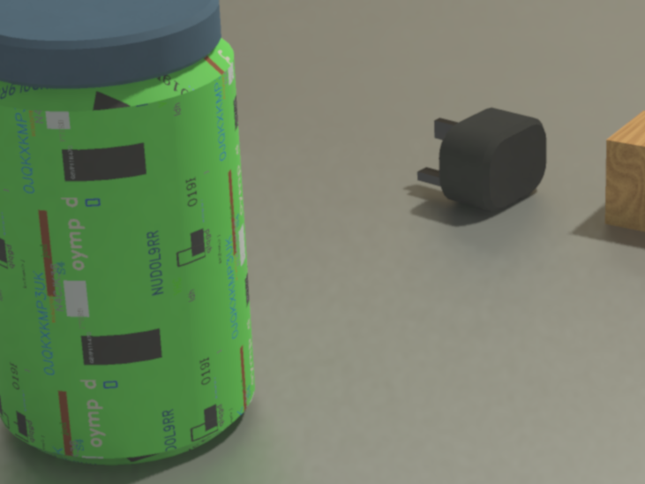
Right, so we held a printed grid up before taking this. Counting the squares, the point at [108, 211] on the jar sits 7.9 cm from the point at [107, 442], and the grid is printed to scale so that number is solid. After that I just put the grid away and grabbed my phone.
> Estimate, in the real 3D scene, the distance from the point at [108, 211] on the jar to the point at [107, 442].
7.9 cm
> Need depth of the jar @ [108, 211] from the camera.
58.6 cm
